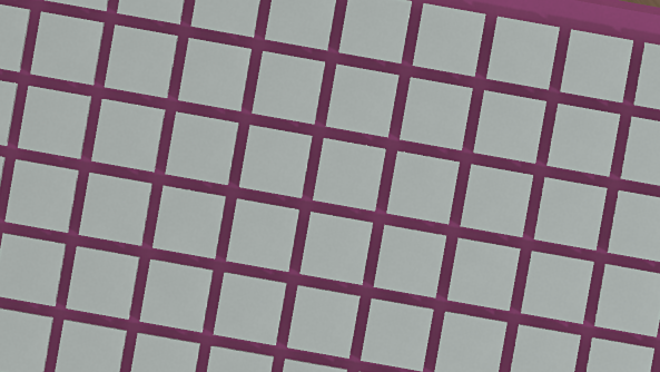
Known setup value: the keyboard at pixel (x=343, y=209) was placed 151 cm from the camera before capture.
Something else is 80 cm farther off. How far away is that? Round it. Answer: It works out to 231 cm.
